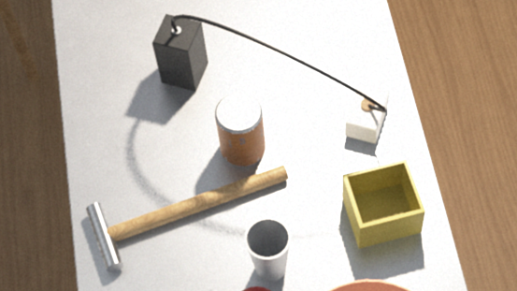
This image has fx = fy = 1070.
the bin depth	1.68m
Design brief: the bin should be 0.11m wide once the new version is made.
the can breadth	0.07m
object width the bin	0.12m
